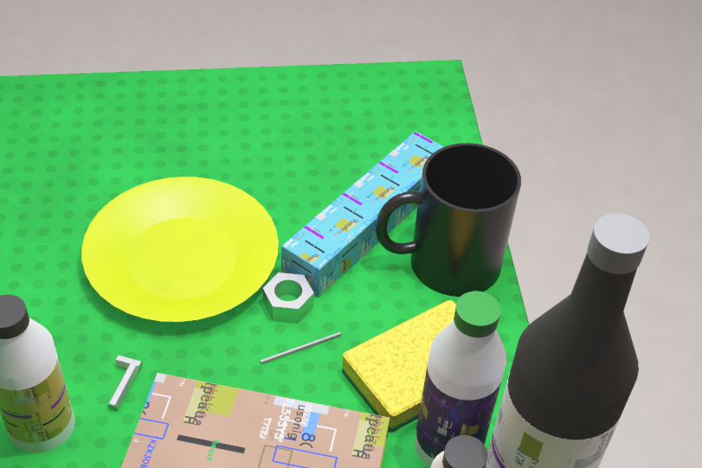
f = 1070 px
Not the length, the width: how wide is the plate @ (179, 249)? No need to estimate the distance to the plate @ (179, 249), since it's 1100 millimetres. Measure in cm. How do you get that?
Depth ≈ 110.0 cm, as given
Edge pixels: (82, 260), (277, 238)
Apparent size = √((277 - 82)² + (260 - 238)²) = 196 px
Real size = depth · apparent size / focal length = 110.0 · 196 / 1070 = 20.1 cm
